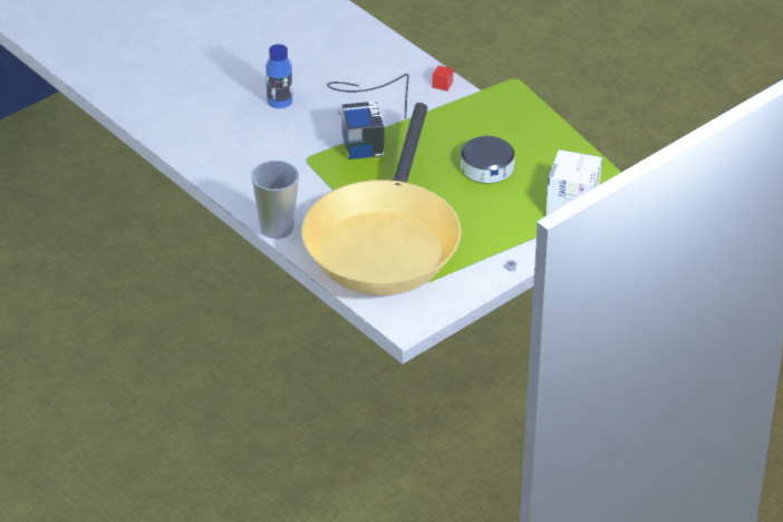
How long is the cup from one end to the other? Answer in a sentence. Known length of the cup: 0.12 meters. The longest visible dimension of the cup is 0.12 meters.
